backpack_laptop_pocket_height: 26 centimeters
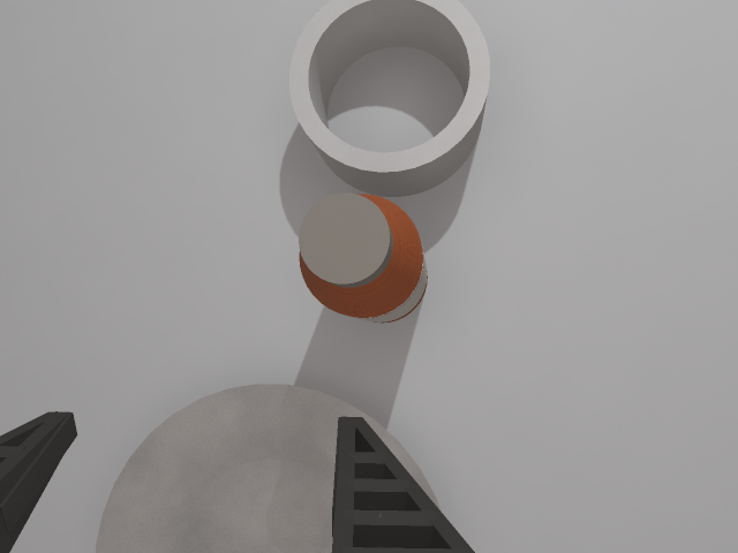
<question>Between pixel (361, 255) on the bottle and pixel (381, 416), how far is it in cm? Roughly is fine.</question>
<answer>14</answer>
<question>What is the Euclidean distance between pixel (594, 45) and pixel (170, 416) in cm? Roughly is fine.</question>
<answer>30</answer>
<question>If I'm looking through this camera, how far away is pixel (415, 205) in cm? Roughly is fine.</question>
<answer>32</answer>
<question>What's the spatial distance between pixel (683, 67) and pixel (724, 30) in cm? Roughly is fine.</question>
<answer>3</answer>
